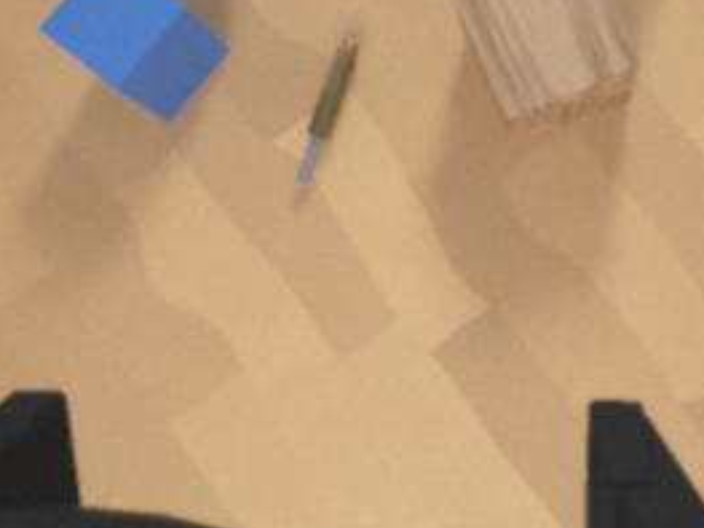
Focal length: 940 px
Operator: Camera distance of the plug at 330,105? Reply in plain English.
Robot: Around 32.8 centimetres.
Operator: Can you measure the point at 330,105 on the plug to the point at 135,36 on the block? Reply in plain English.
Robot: My estimate is 6.4 centimetres.
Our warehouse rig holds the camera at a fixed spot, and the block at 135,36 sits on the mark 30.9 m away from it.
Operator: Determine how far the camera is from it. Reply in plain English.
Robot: I think there's been a mix-up: it looks like 30.9 centimetres, not 30.9 m.
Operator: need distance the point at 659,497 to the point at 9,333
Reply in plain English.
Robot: Just about 29.6 centimetres.
